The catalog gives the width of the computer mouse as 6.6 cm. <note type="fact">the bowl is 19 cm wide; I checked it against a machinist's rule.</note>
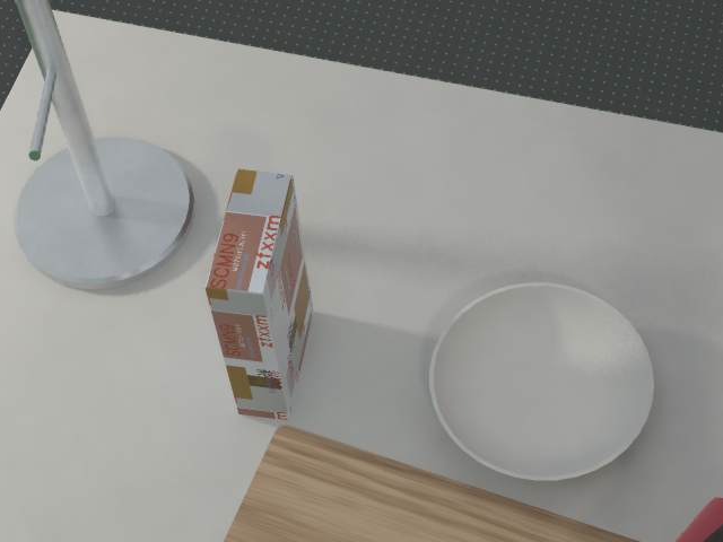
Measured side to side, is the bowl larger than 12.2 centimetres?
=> yes
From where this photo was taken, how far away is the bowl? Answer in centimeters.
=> 130.7 centimetres
